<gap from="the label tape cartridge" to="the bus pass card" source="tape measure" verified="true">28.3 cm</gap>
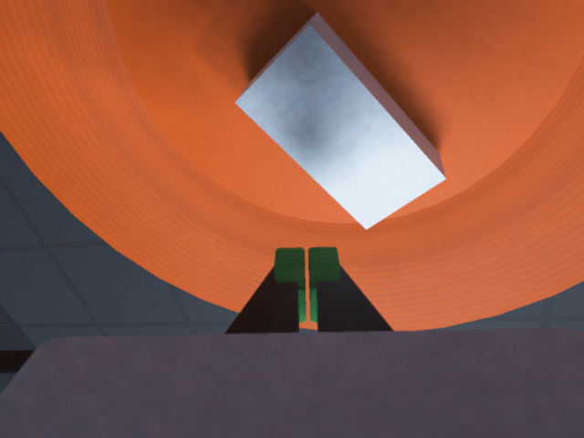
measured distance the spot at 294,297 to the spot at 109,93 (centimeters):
10.7
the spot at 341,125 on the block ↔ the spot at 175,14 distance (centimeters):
6.5
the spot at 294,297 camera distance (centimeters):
10.1
